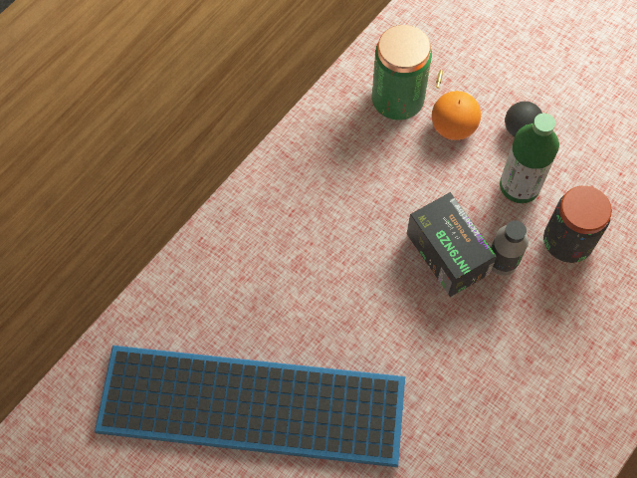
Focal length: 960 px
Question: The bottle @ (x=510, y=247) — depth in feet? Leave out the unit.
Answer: 4.6

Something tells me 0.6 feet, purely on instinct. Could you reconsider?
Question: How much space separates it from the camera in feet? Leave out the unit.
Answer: 4.6

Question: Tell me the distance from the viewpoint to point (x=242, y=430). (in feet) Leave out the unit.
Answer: 4.5

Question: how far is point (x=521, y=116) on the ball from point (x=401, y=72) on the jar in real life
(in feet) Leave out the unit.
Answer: 0.7

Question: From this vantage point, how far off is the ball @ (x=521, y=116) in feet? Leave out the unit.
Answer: 5

